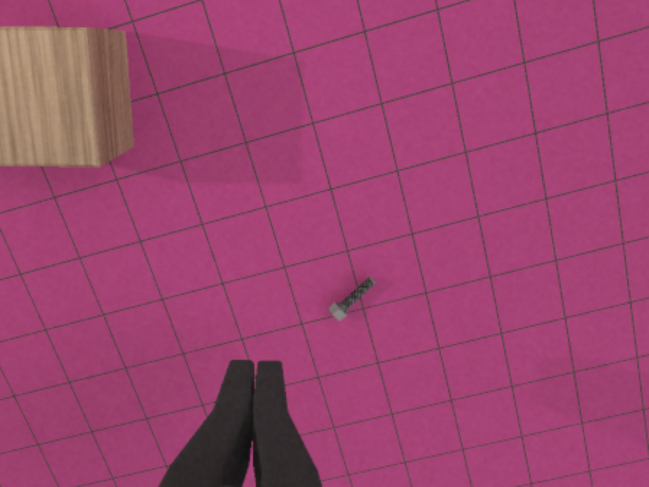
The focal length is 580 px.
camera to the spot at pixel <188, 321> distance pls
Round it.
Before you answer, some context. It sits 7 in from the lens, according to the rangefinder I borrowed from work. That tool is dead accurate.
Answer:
7 in
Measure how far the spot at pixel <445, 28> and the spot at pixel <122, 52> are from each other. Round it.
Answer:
3 in
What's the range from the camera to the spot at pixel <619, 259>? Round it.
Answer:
7 in
